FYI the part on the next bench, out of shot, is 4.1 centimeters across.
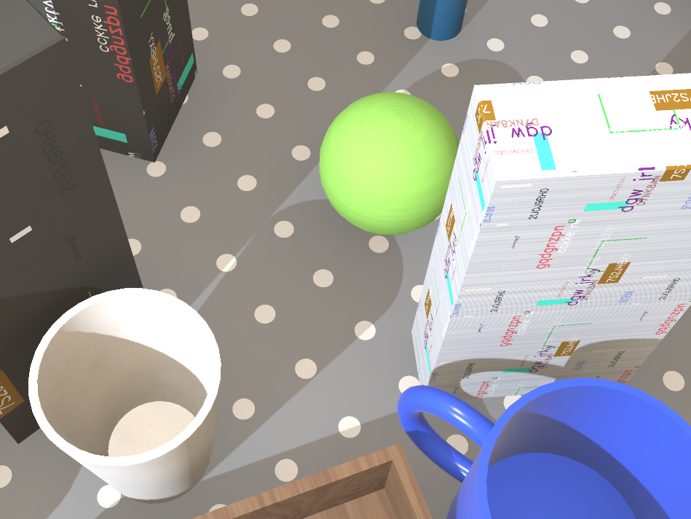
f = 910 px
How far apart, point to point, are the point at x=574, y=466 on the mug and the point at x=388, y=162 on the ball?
15.2 centimeters

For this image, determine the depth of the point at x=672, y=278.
31.9 centimeters

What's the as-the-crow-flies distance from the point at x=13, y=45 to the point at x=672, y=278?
22.7 centimeters

